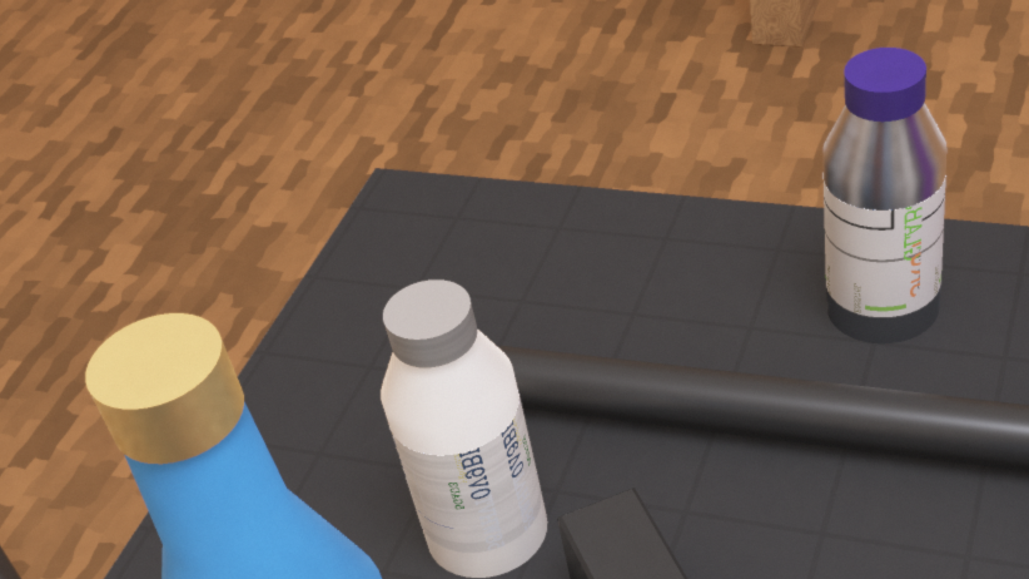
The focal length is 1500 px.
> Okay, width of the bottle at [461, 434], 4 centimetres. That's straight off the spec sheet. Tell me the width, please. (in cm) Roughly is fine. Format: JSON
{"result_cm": 4}
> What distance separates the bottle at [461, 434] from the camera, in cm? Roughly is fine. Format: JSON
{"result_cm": 45}
